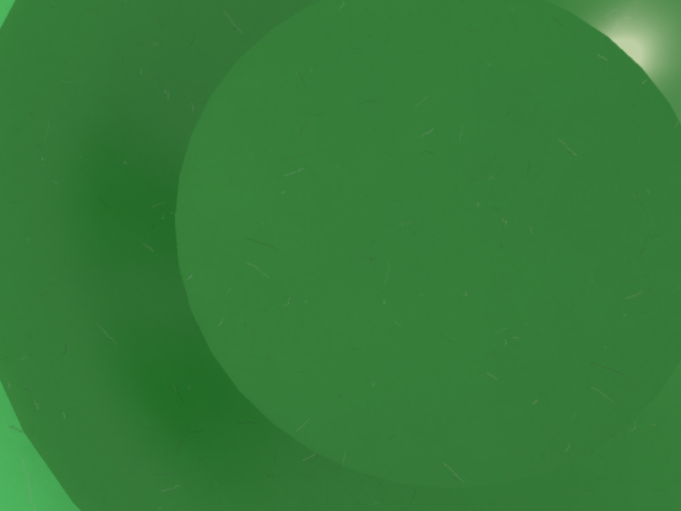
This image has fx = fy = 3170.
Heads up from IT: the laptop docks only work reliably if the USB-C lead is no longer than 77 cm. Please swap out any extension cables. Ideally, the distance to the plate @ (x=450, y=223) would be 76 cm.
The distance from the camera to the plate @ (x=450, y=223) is 56 cm.
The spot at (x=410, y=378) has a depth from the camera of 55 cm.
